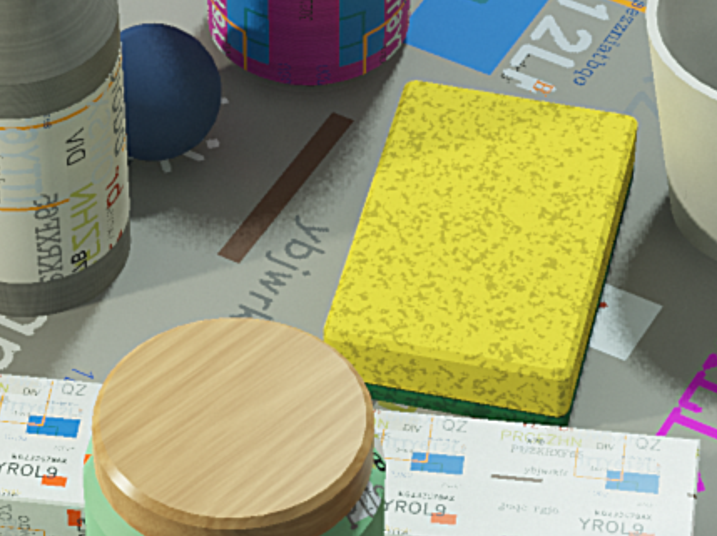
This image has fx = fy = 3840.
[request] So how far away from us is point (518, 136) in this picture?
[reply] 117.1 centimetres
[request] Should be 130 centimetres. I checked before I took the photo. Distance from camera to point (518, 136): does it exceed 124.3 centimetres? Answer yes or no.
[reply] Yes
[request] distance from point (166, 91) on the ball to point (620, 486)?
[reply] 22.9 centimetres
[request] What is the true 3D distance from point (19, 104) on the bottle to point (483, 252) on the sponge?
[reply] 16.4 centimetres
